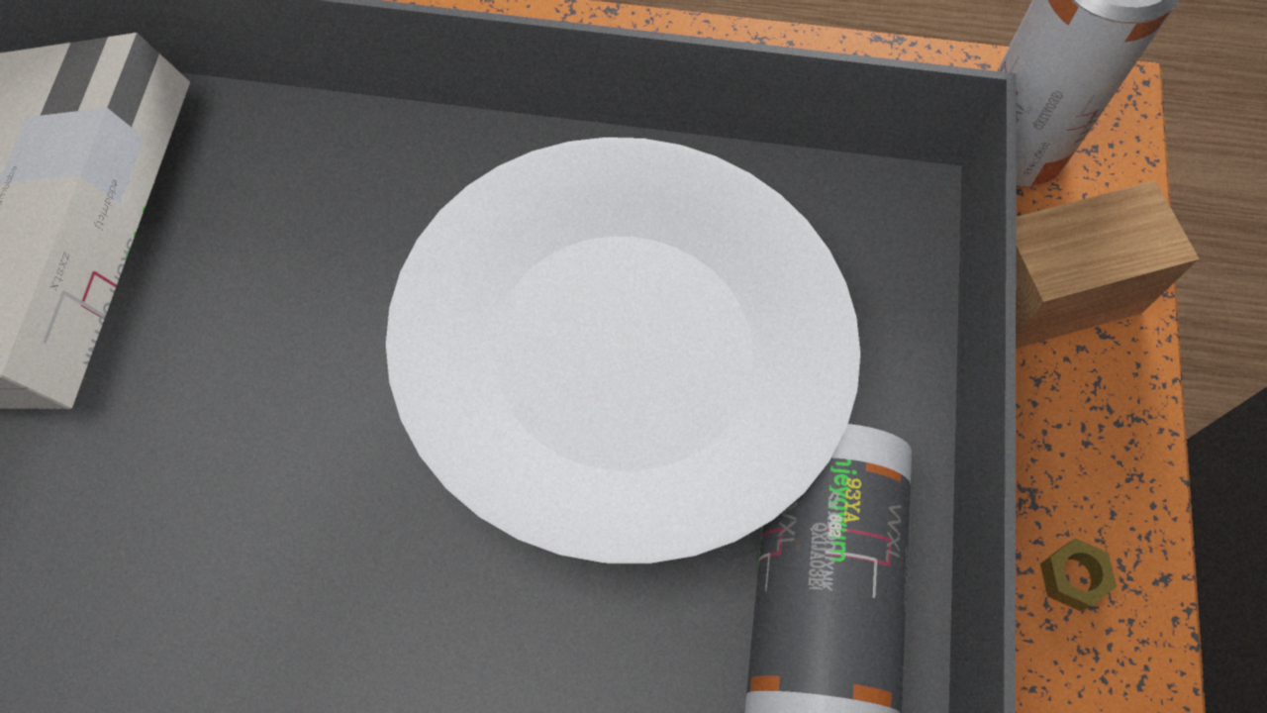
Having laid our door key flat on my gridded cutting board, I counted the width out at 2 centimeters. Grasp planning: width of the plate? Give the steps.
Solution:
Distance ≈ 44.6 cm
Endpoints: (386, 344), (859, 356)
Span in pixels = √((859 − 386)² + (356 − 344)²) = 473 px
Focal length ≈ 1070 px
Real span = distance × span in pixels / focal length = 44.6 × 473 / 1070 = 19.7 cm
